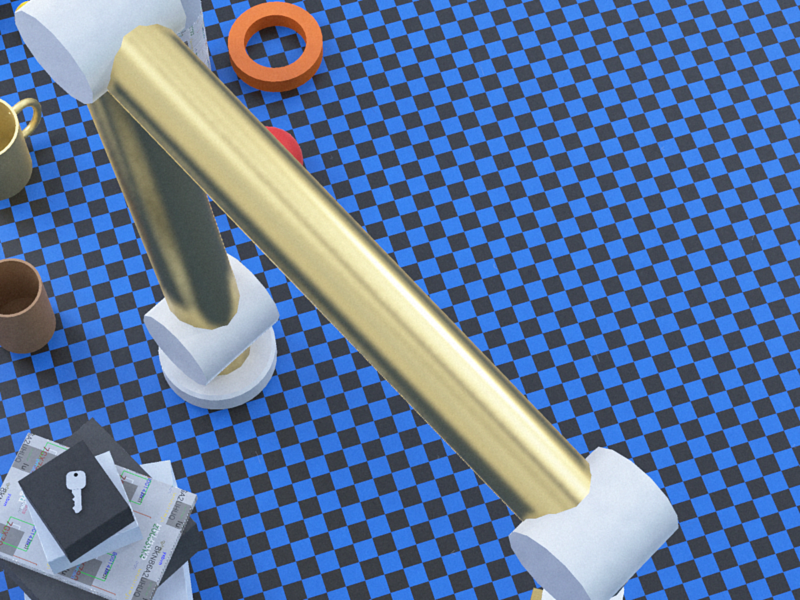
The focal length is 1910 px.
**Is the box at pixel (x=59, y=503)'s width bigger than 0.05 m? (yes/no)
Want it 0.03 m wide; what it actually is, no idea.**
yes

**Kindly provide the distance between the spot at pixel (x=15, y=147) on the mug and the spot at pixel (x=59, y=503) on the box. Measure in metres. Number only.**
0.54

